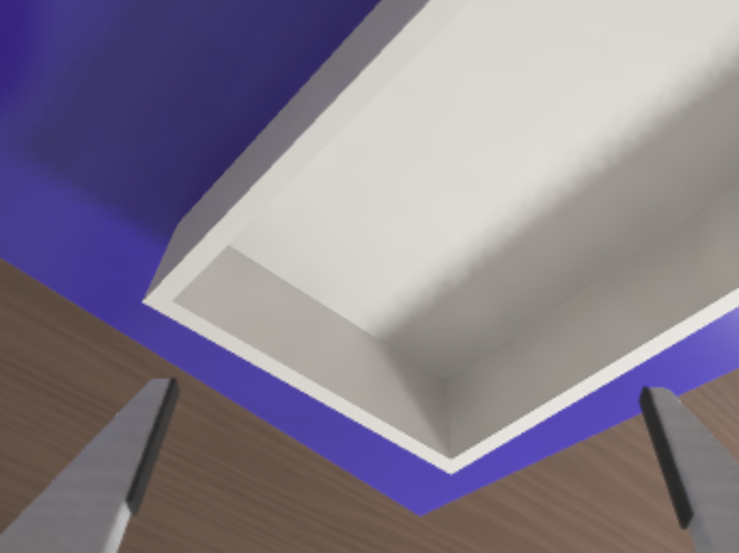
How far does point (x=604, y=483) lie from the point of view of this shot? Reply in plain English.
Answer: Measured from the camera, point (x=604, y=483) is 14.2 in away.
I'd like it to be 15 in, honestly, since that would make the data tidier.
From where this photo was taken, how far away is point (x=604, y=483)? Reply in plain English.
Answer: In camera coordinates, point (x=604, y=483) has a depth of 14.2 in.
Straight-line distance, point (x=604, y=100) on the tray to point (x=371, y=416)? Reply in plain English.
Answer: Measured in 3D, the distance from point (x=604, y=100) on the tray to point (x=371, y=416) is 5.6 in.
